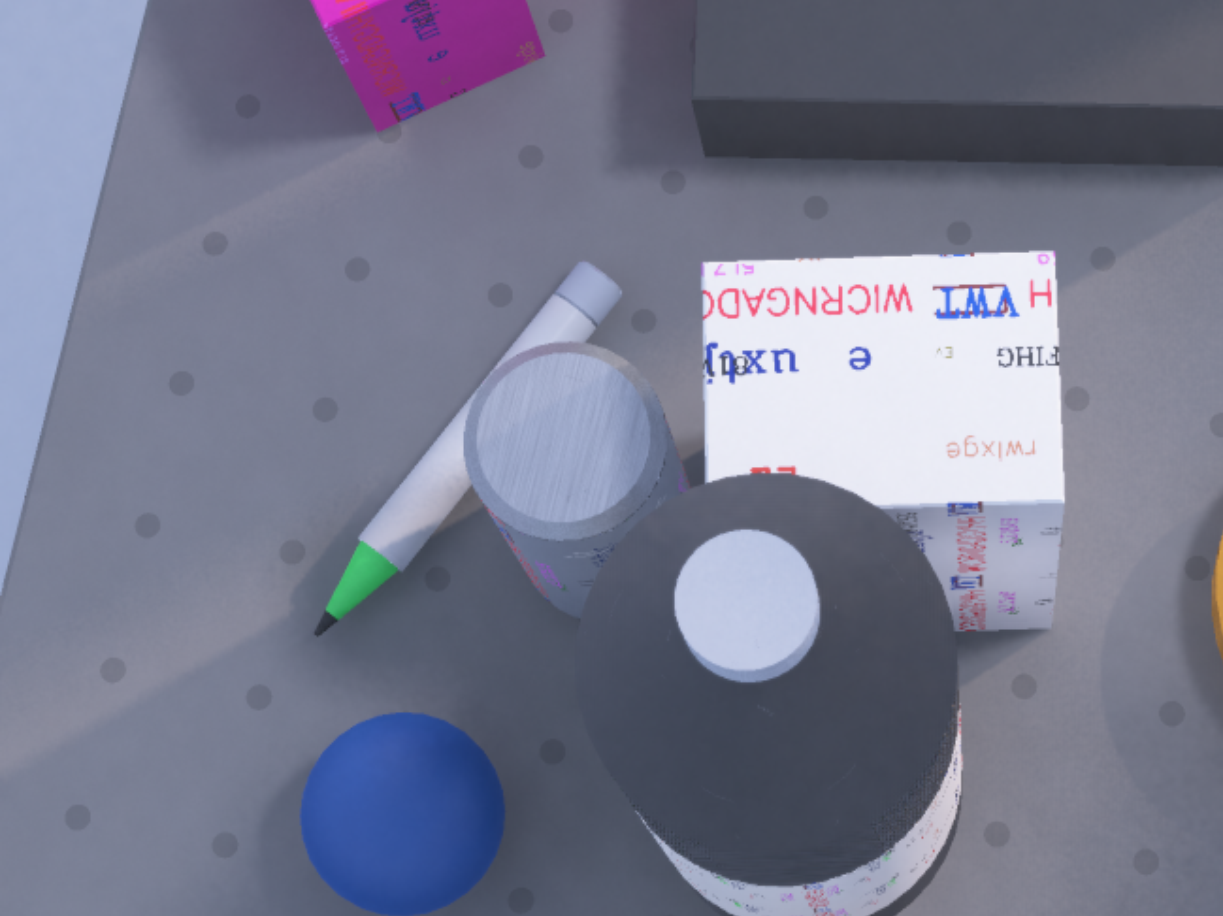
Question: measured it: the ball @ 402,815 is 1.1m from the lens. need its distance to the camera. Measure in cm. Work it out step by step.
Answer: Depth ≈ 110.0 cm (your figure)
No estimate is needed, so the answer is 110.0 cm.
